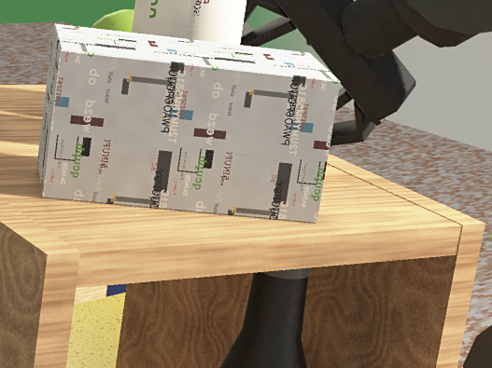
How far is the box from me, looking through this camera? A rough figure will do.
That's 28 inches.
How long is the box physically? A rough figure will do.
It's about 6 inches long.
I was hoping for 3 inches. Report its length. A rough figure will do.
It comes to about 6 inches.
